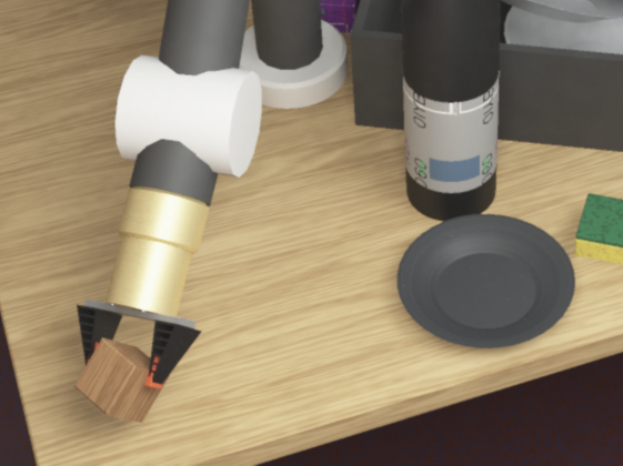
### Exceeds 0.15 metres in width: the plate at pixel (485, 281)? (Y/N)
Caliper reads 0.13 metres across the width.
N

